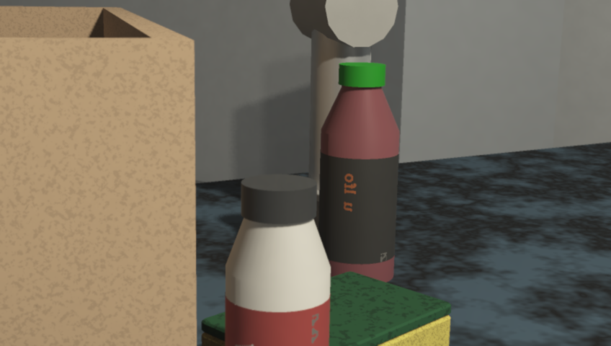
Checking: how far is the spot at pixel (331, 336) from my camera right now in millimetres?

411mm

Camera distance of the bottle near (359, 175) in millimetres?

549mm

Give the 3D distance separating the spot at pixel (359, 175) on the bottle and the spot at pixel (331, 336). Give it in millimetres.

158mm

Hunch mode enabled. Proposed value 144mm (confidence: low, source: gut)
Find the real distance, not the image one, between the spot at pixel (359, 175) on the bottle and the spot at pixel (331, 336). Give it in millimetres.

158mm

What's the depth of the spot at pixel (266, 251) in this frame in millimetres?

333mm

